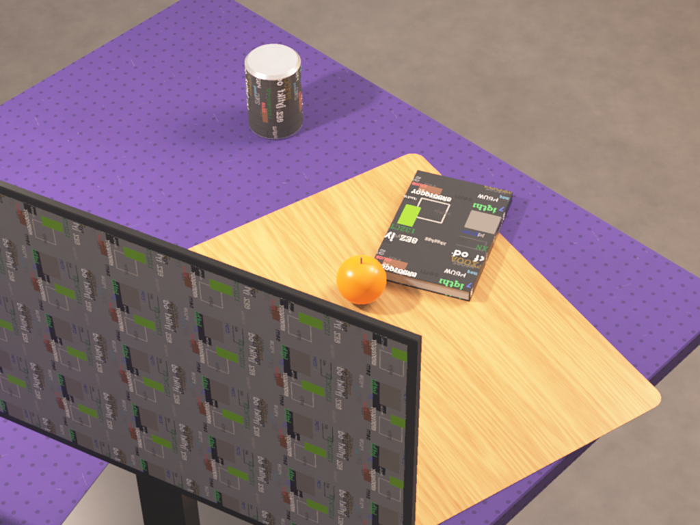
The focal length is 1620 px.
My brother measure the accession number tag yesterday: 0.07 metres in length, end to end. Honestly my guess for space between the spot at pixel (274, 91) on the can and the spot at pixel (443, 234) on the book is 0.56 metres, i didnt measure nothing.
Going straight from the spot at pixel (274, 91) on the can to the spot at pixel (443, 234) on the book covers 0.3 metres.
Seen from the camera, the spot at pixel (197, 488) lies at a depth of 1.61 metres.
